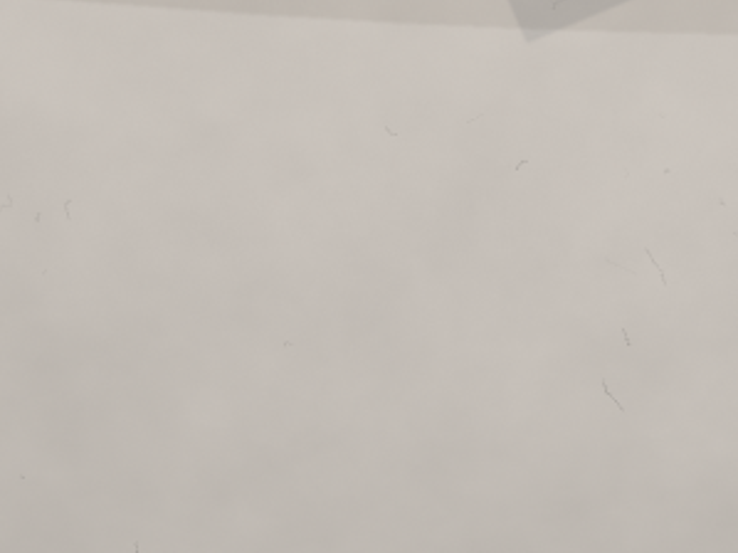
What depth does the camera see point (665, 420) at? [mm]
approx. 555 mm

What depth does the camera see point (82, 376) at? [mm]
approx. 540 mm

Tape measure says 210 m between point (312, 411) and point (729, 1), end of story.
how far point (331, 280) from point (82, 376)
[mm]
approx. 98 mm

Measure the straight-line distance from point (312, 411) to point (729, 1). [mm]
That 210 m doesn't fit this picture. I'd estimate 208 mm.

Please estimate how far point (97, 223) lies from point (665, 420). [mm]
approx. 220 mm

